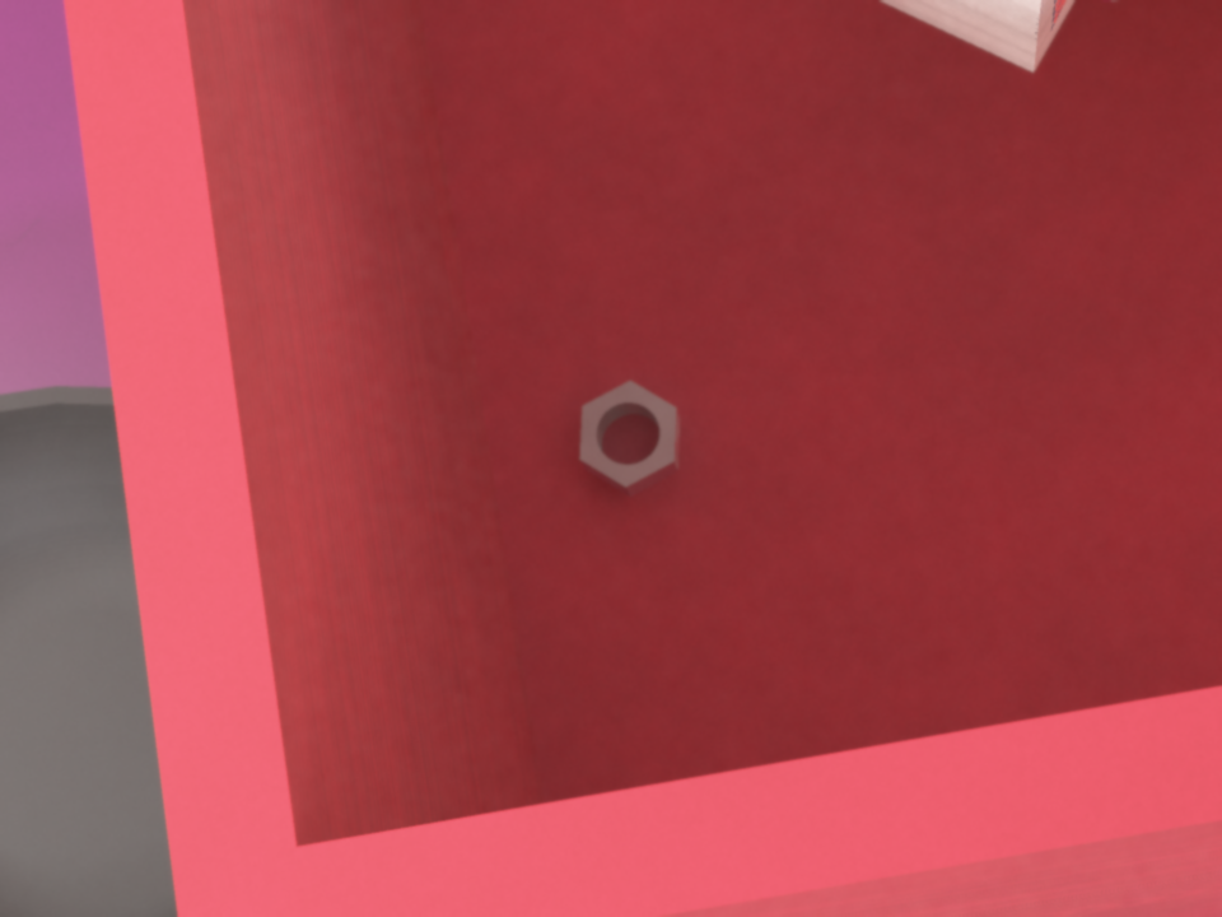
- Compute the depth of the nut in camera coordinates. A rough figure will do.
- 0.49 m
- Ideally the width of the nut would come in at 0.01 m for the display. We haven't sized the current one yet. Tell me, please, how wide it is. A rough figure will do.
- 0.02 m
